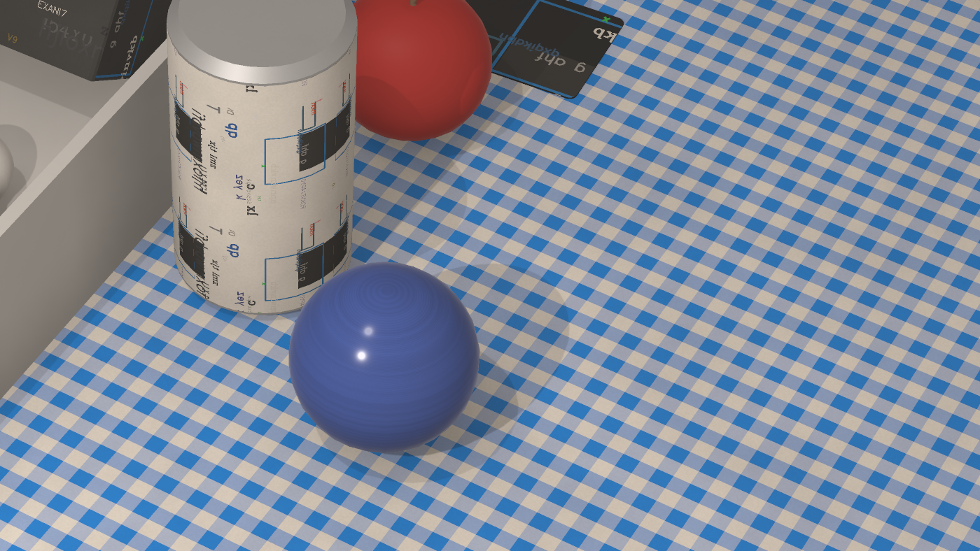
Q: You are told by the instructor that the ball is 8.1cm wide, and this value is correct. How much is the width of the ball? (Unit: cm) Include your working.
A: Physical size ~ 8.1 cm (given)
So the width is 8.1 cm.
